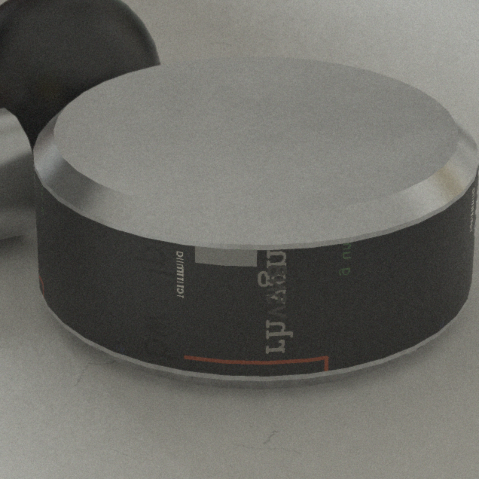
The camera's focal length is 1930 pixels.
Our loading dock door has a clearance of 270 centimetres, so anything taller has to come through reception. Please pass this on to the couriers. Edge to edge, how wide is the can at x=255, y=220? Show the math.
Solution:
Depth: about 35.9 cm
Edges: (36, 222), (475, 222)
Size in the image = 475 - 36 = 439 px
Physical size = depth * size in the image / focal length = 35.9 * 439 / 1930 = 8.2 cm
